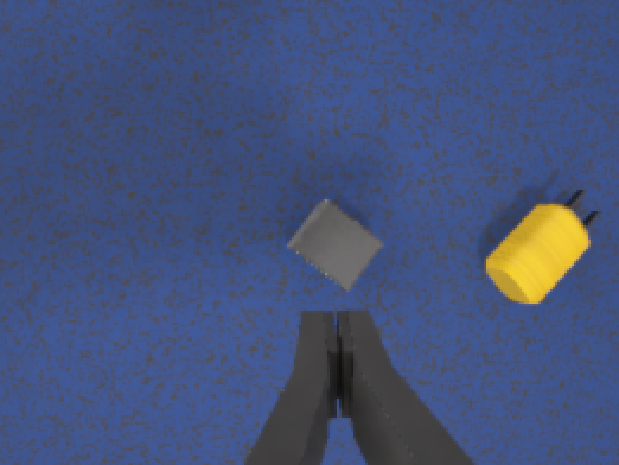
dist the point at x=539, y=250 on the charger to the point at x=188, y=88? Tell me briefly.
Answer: 17cm or so.
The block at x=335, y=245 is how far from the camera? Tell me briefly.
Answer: Somewhere near 20cm.
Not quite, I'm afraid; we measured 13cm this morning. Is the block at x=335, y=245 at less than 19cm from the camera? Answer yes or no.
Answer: Yes.
